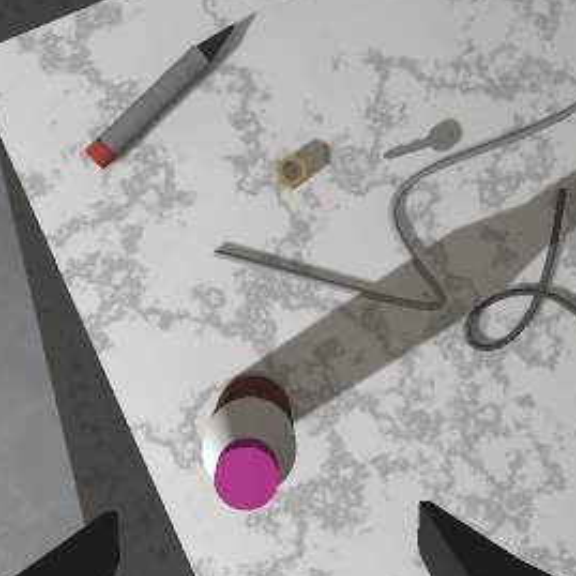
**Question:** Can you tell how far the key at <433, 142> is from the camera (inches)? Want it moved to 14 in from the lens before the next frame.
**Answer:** 13.3 in

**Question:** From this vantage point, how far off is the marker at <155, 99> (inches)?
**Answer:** 12.4 in

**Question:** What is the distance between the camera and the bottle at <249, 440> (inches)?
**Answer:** 9.1 in

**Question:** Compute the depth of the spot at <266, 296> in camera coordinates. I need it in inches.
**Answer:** 13.4 in

